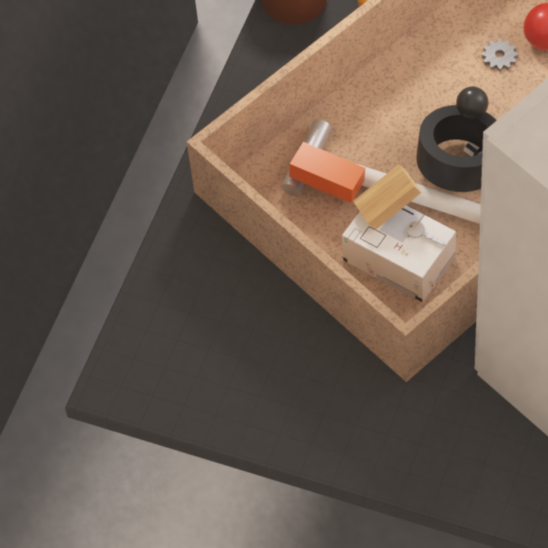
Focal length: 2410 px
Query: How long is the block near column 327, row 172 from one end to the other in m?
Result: About 0.1 m
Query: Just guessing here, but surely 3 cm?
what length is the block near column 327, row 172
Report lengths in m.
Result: About 0.1 m
